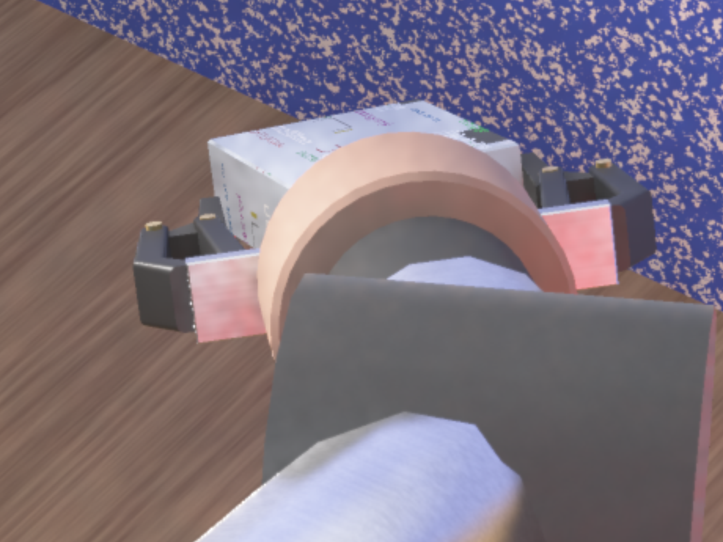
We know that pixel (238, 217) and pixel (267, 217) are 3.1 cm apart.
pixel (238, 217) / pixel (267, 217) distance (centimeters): 3.1
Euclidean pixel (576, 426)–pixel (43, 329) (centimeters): 46.7
